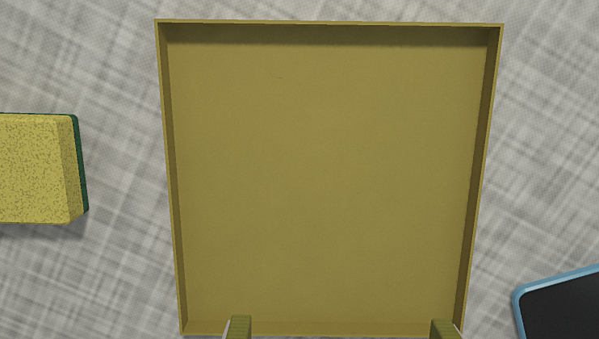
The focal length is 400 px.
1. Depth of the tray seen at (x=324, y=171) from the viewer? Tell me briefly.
10.6 inches.
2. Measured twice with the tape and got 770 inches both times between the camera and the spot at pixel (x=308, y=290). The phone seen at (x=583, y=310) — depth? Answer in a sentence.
I'd say 11.3 inches.
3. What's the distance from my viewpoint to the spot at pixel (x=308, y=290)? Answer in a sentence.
It looks closer to 11.5 inches, so I'd double-check that 770 inches.
